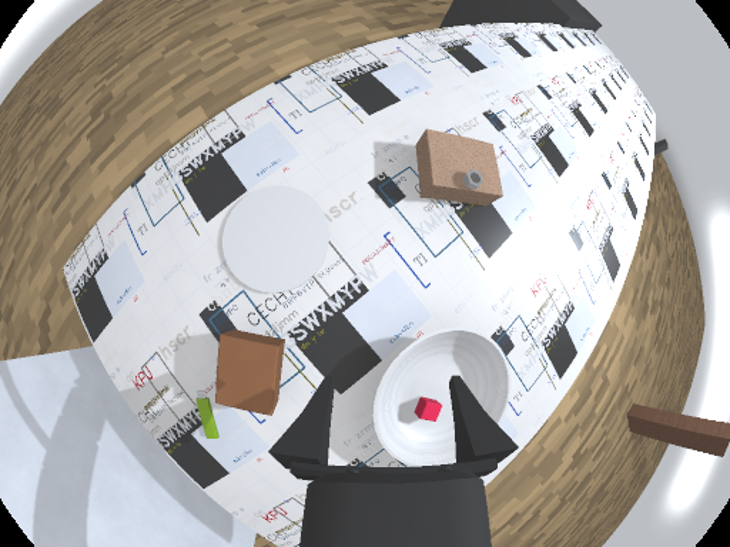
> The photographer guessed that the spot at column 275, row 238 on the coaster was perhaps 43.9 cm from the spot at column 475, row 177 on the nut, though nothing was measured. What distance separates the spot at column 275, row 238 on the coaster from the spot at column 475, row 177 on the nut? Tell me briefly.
Roughly 18.9 cm in a straight line.
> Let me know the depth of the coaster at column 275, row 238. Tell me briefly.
Maybe 21.9 cm.
